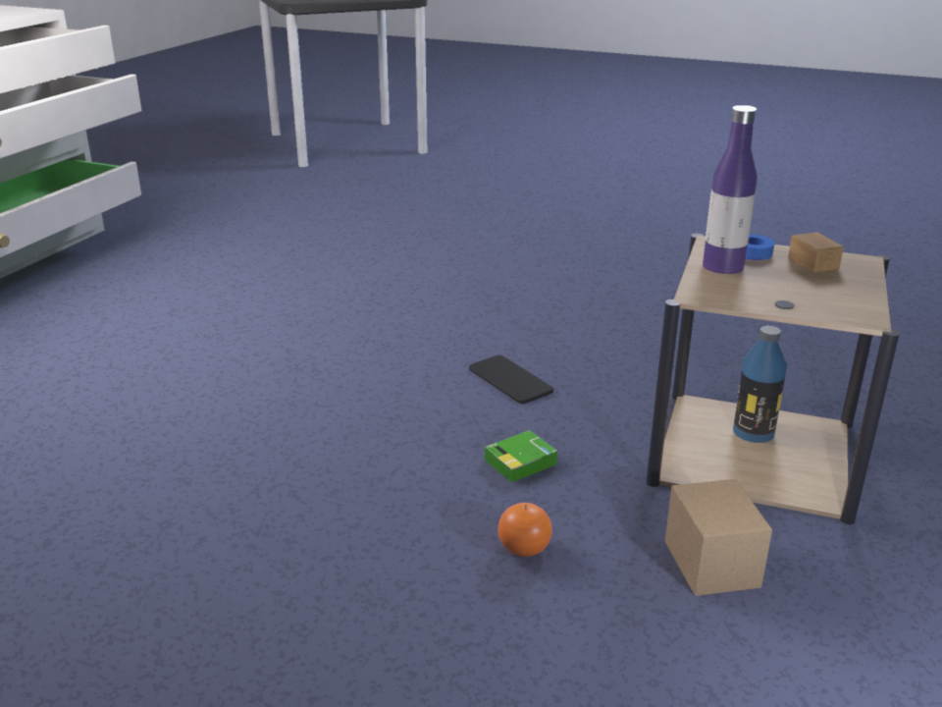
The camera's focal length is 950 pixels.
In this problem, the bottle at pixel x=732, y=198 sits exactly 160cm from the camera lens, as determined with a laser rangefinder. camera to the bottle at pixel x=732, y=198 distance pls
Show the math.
Depth ~ 160.0 cm (from the question)
Answer: 160.0 cm
